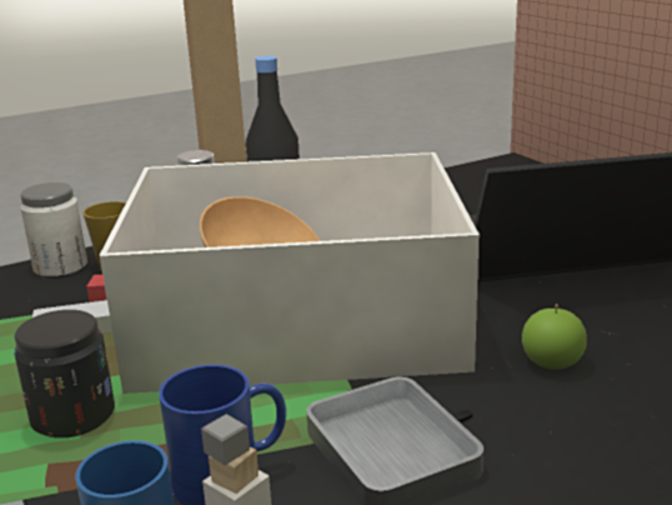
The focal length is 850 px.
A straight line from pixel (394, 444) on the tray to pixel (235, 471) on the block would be 11 inches long.
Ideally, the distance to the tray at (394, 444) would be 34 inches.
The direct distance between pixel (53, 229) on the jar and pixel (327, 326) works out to 20 inches.
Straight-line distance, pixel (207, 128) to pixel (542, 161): 95 inches.
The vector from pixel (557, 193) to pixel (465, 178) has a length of 21 inches.
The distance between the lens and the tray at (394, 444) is 33 inches.
